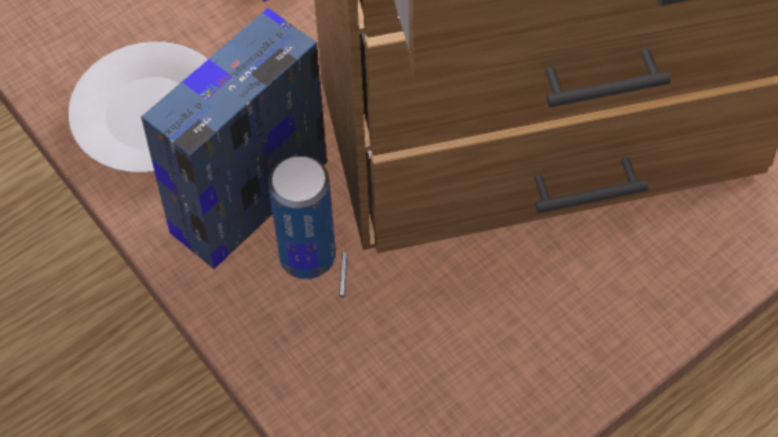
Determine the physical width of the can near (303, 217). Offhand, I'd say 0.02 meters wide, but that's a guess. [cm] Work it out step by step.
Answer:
Depth ≈ 139.0 cm
Opposite edges: (273, 220), (332, 215)
Size in the image = √((332 - 273)² + (220 - 215)²) = 59 px
Focal length ≈ 1590 px
Physical size = depth × size in the image / focal length = 139.0 × 59 / 1590 = 5.2 cm
